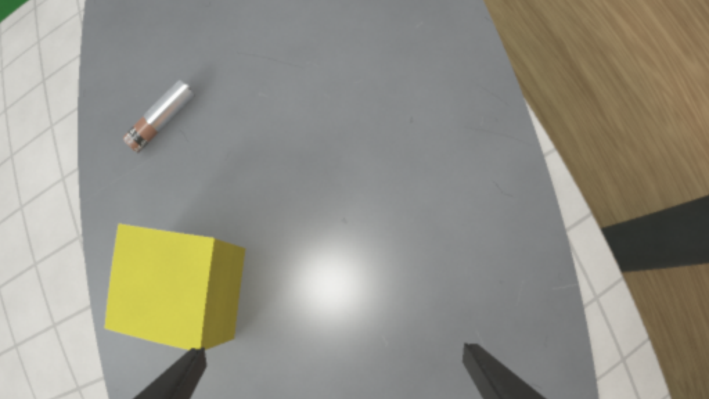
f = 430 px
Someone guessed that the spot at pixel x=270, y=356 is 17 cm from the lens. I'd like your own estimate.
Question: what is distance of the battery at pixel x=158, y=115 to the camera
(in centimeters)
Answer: 23.4

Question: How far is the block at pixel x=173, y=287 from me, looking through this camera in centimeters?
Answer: 17.7

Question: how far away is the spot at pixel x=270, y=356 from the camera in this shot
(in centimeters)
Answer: 21.9

